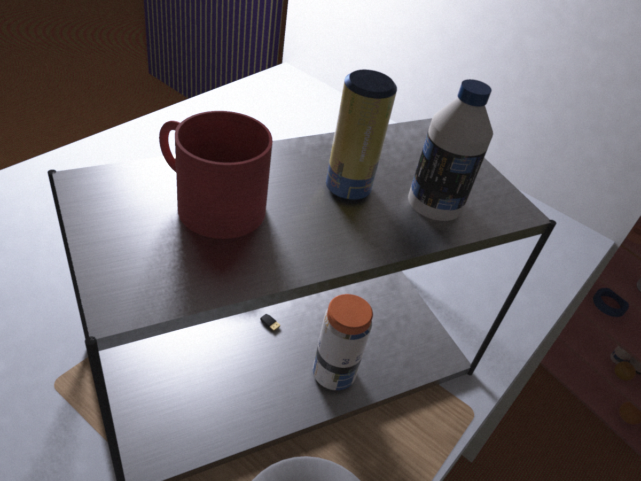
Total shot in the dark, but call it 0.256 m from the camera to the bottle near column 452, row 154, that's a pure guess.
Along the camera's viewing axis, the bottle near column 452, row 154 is 0.575 m out.
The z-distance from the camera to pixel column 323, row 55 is 1.429 m.
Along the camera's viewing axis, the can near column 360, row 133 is 0.574 m out.
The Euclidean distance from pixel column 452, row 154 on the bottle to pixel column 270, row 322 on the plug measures 0.405 m.
